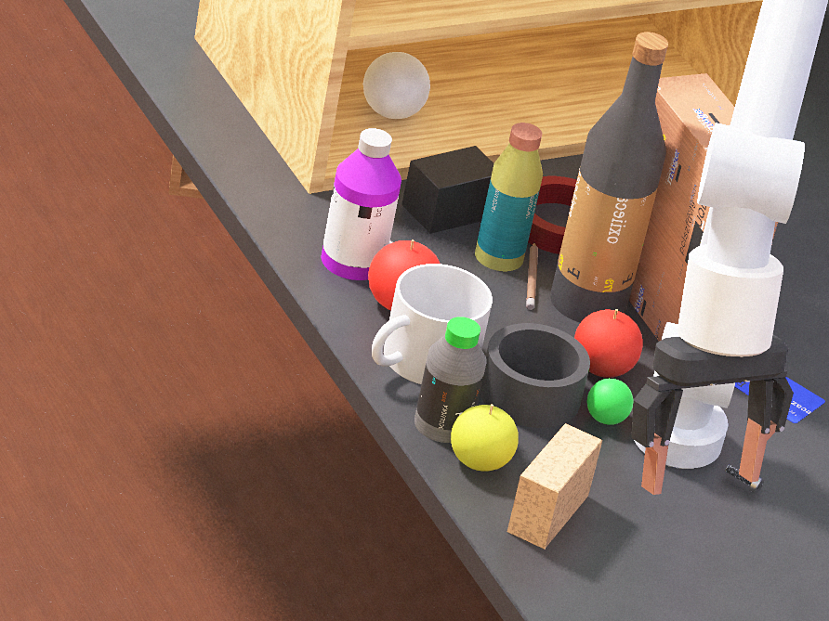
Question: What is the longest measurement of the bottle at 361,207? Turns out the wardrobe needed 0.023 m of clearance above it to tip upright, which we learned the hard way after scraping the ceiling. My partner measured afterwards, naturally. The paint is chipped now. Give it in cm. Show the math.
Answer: Depth ~ 300.3 cm
Opposite edges: (349, 279), (377, 129)
Span in pixels = sqrt((377 - 349)**2 + (279 - 129)**2) = 153 px
Focal length ~ 3160 px
Actual span = depth * span in pixels / focal length = 300.3 * 153 / 3160 = 14.5 cm
